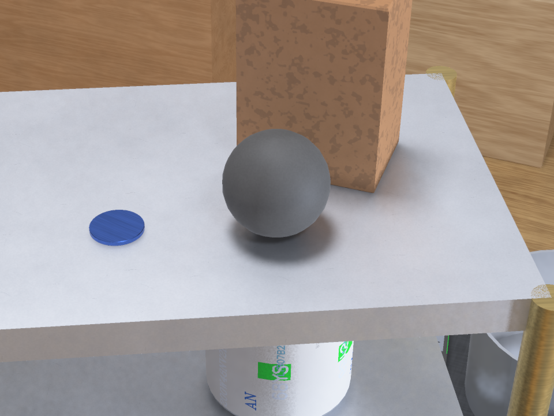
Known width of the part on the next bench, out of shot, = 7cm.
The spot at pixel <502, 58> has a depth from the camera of 234cm.
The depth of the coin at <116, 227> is 44cm.
